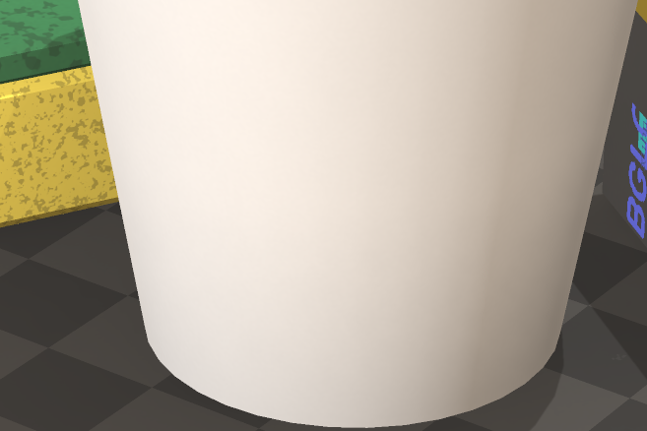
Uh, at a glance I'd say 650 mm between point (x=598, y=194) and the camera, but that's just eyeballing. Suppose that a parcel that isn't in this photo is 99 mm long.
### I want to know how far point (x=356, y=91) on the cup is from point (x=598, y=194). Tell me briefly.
The Euclidean distance from point (x=356, y=91) on the cup to point (x=598, y=194) measures 106 mm.

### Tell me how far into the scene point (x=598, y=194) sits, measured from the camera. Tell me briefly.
The depth of point (x=598, y=194) is 661 mm.

